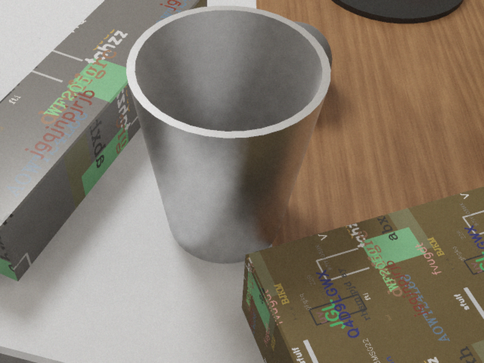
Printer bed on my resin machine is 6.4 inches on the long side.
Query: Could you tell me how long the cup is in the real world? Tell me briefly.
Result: around 4 inches
